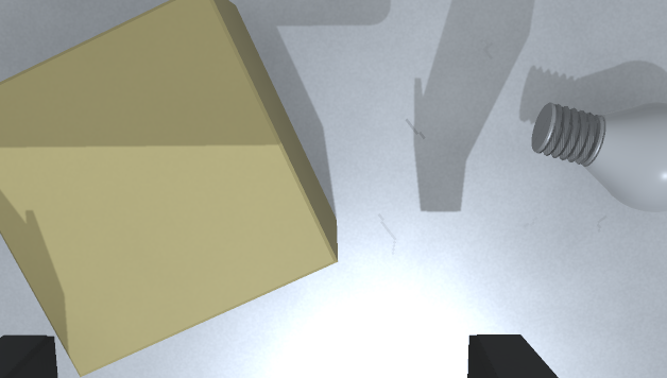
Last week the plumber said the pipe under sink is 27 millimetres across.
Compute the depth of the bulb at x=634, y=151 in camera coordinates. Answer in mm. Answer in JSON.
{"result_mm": 143}
